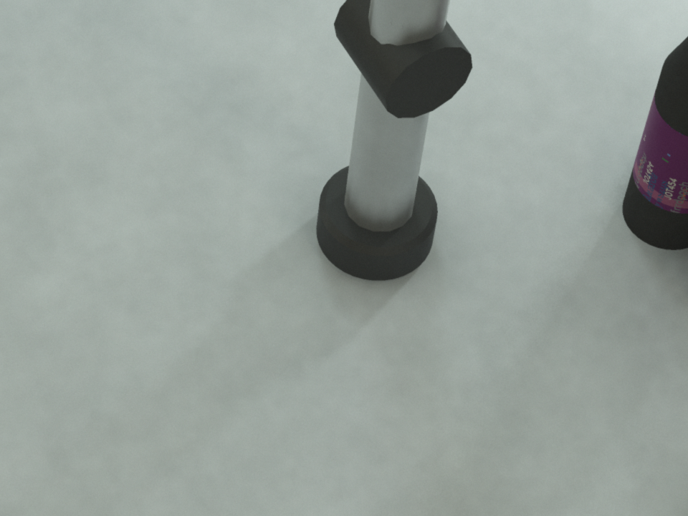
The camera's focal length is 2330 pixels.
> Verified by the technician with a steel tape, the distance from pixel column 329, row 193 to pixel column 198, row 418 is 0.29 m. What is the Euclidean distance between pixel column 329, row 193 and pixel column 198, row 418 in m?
0.29
